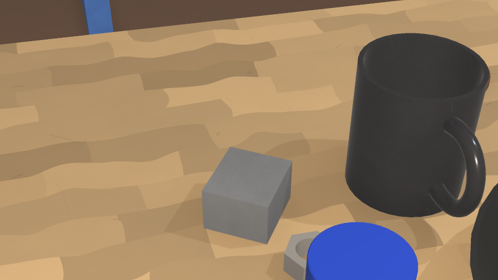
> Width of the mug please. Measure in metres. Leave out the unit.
0.071
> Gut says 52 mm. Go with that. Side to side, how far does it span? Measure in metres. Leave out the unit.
0.071
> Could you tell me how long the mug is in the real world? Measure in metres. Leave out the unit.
0.109
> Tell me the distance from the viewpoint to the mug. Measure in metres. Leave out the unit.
0.4
